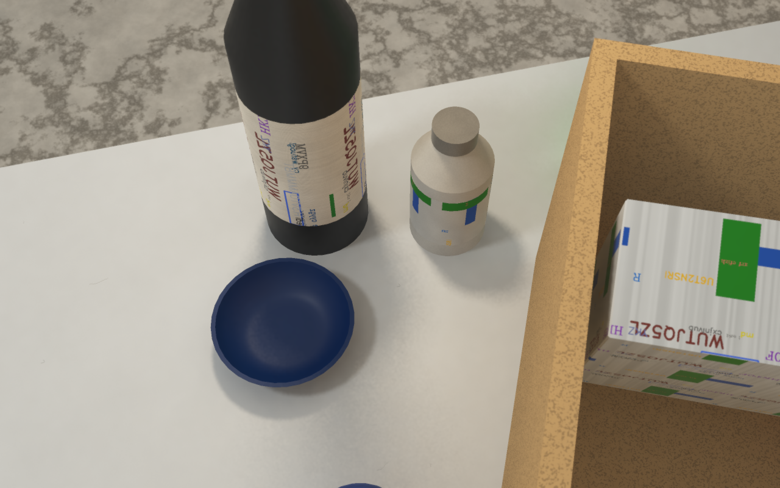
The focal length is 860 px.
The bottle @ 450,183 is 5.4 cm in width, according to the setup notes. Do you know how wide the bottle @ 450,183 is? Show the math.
Real size = 5.4 cm (as stated)
There's nothing to calculate: the width is 5.4 cm.
